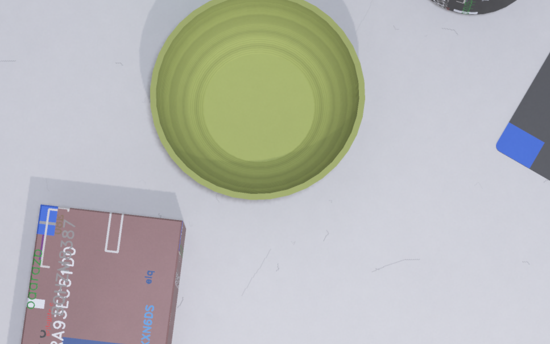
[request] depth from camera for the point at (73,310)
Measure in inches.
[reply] 37.7 in
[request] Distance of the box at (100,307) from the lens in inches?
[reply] 37.7 in
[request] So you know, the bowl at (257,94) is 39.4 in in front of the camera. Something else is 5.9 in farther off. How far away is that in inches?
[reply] 45.3 in
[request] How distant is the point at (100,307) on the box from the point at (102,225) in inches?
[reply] 1.6 in
